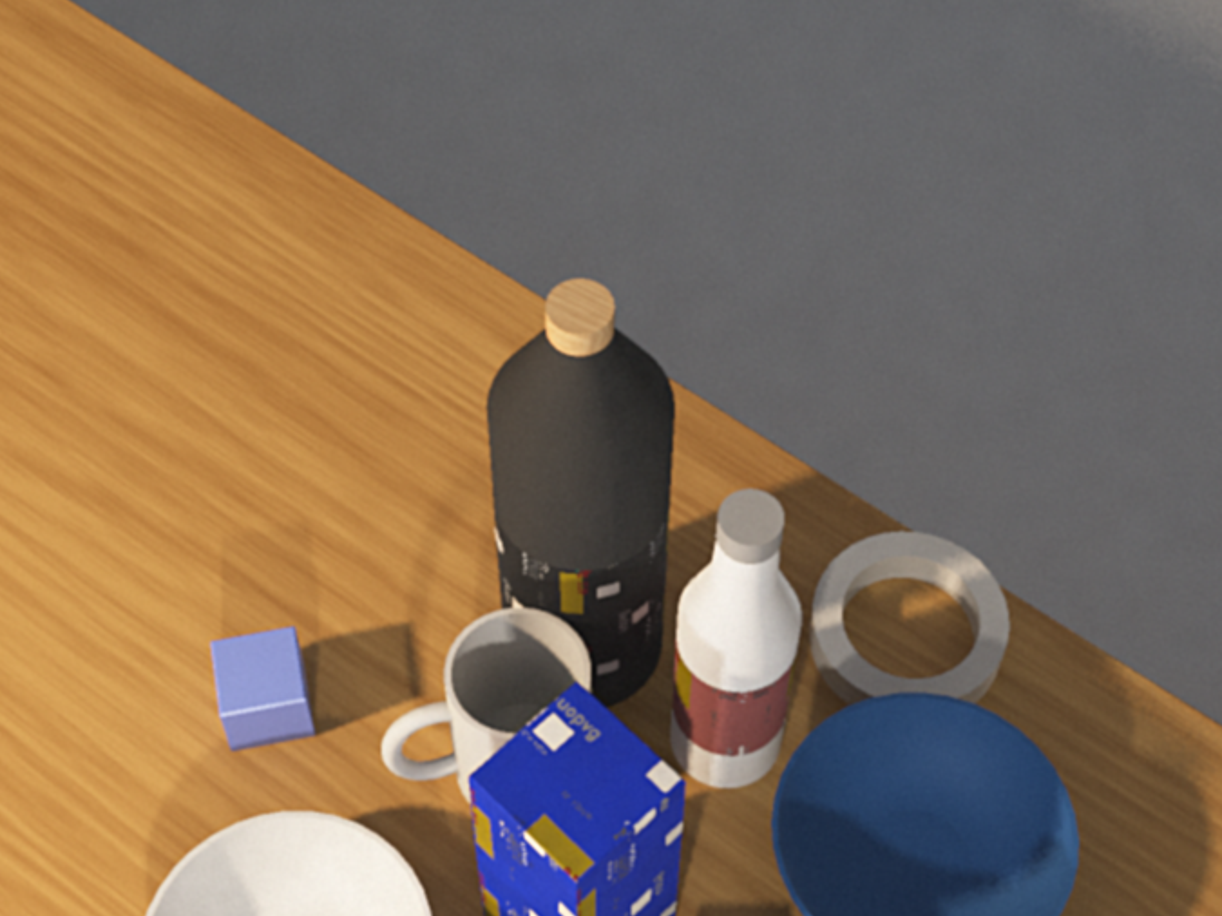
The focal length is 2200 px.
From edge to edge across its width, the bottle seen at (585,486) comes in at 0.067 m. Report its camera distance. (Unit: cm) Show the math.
True size = 6.7 cm (from the question)
Endpoints: (493, 493), (670, 493)
Size in the image = 670 - 493 = 177 px
Distance from the camera = focal length * true size / size in the image = 2200 * 6.7 / 177 = 83.3 cm
